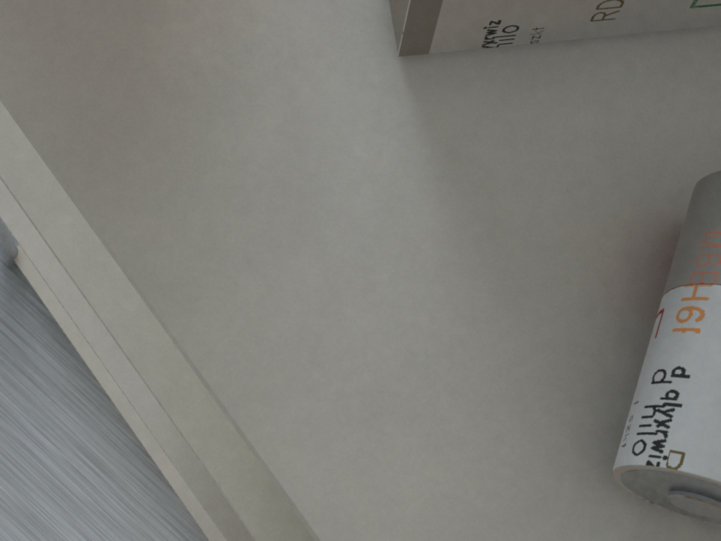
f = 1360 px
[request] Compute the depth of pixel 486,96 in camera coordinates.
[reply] 288 millimeters.
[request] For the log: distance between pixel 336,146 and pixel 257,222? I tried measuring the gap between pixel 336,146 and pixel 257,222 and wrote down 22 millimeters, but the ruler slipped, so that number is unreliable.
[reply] 24 millimeters.
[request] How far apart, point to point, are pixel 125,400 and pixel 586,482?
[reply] 458 millimeters.
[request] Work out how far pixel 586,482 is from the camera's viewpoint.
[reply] 264 millimeters.
